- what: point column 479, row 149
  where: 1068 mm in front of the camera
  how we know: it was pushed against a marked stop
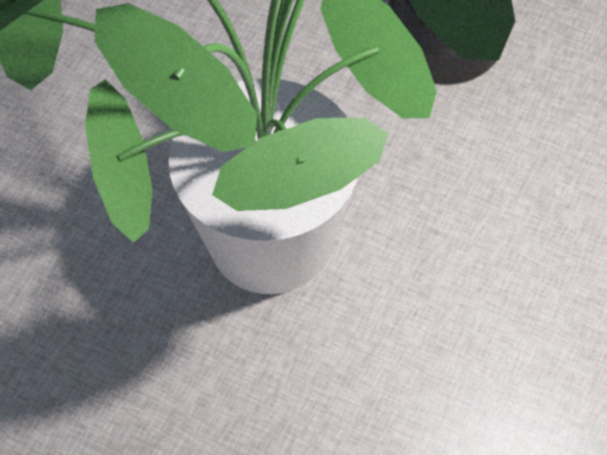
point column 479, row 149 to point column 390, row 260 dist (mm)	121
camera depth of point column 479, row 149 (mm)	1068
